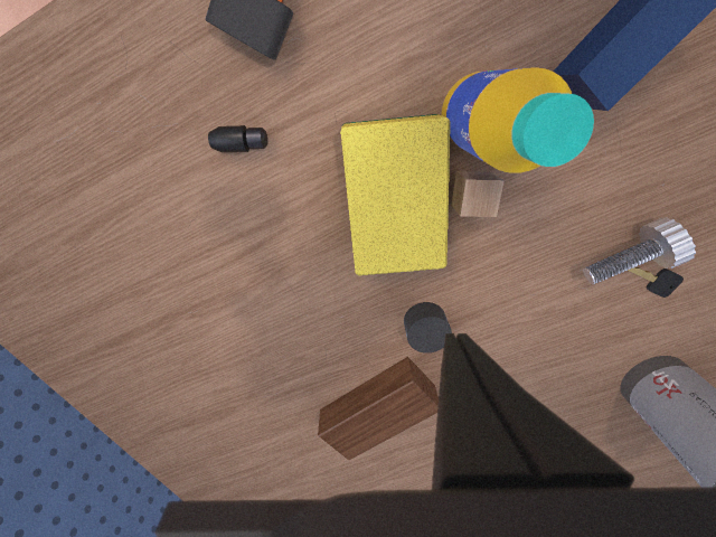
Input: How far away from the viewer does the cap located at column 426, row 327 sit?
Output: 317 millimeters
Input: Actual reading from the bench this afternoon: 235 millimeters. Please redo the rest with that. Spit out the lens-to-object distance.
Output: 235 millimeters
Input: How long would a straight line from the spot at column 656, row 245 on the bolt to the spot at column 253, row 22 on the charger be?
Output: 242 millimeters
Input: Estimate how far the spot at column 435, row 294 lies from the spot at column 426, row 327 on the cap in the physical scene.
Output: 24 millimeters
